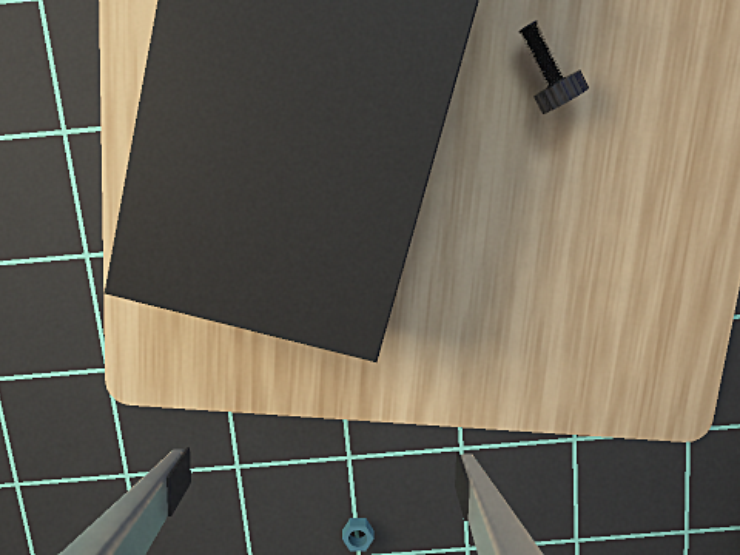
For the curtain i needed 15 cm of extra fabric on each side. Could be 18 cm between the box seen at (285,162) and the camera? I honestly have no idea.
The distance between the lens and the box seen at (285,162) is 19.2 cm.
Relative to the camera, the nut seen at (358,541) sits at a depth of 26.9 cm.
